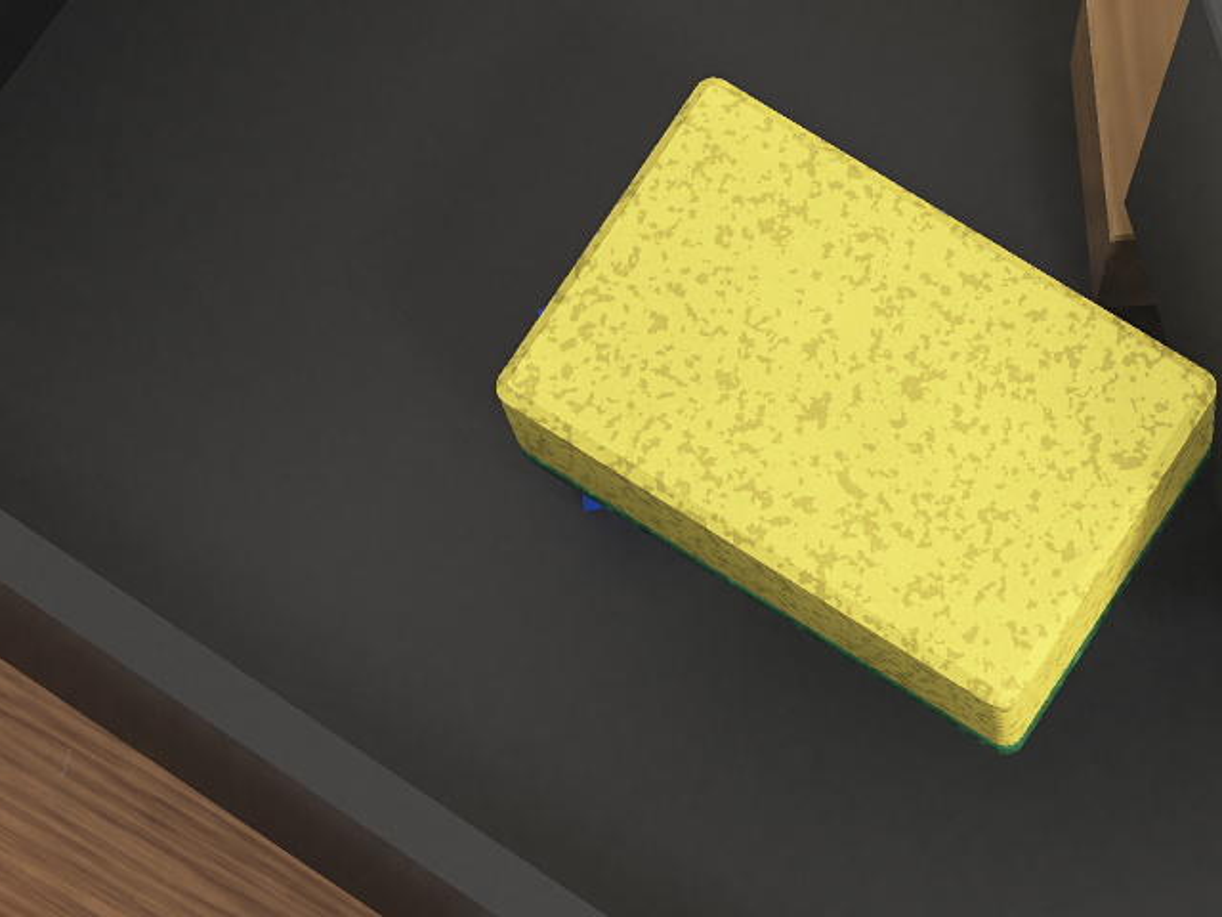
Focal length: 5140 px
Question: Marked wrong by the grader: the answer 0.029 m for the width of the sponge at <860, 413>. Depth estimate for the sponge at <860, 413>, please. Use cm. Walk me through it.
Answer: True size ~ 6.7 cm
Opposite edges: (744, 593), (970, 230)
Size in the image = sqrt((970 - 744)**2 + (593 - 230)**2) = 428 px
Depth = focal length * true size / size in the image = 5140 * 6.7 / 428 = 80.5 cm
